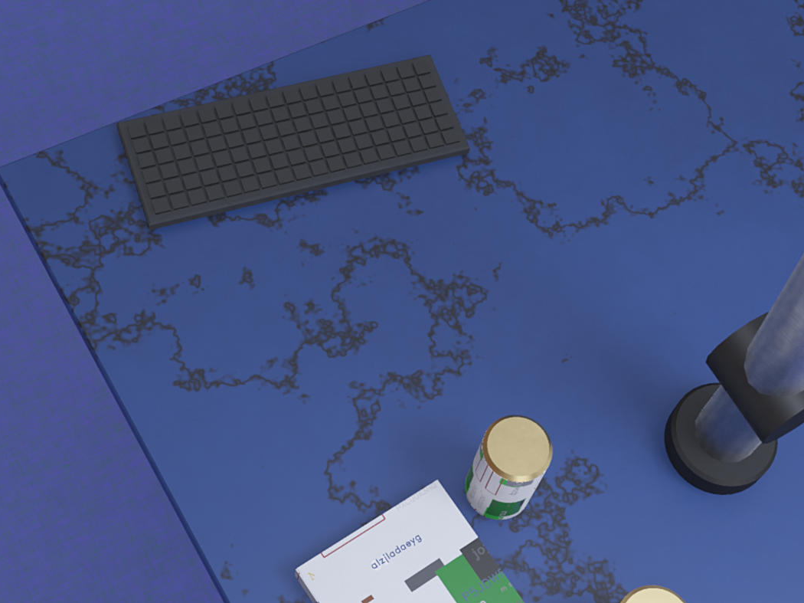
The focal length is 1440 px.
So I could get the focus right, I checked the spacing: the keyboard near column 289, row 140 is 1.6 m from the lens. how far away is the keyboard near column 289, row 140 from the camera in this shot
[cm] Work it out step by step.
Distance from the camera = 160.0 cm (as stated)
There's nothing to calculate: the depth is 160.0 cm.
